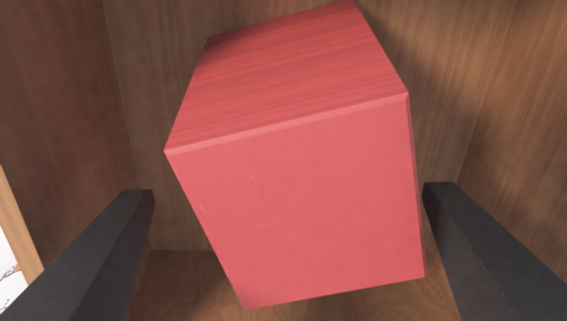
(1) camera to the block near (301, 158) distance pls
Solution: Roughly 8 centimeters
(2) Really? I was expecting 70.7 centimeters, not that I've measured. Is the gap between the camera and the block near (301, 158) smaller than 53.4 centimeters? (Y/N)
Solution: Y
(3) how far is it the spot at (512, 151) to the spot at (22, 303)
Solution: Roughly 13 centimeters
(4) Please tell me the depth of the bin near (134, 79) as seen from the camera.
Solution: Roughly 14.1 centimeters
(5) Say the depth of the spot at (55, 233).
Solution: Roughly 10.1 centimeters
